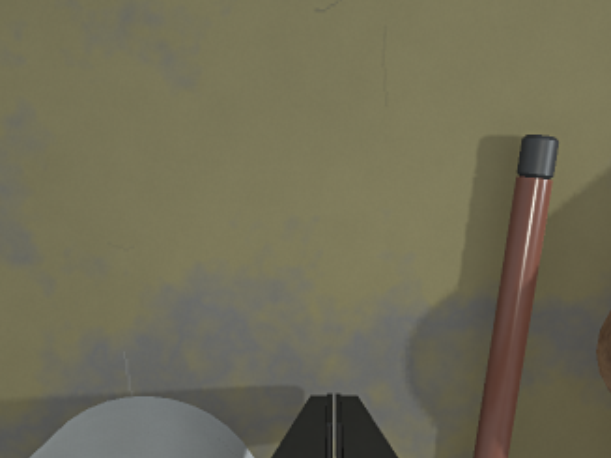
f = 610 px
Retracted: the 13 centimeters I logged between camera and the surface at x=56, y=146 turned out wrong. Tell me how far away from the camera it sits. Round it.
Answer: 16 centimeters
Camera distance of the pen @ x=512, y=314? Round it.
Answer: 15 centimeters
